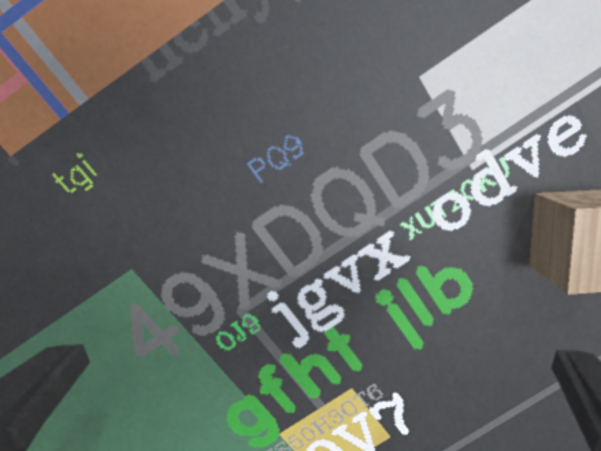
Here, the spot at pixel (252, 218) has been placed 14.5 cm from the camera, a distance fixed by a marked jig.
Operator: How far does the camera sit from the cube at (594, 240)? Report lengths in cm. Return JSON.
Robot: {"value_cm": 11.5}
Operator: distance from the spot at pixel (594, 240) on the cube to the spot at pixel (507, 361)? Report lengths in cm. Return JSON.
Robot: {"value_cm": 5.9}
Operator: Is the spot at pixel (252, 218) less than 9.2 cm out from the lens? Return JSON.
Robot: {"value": false}
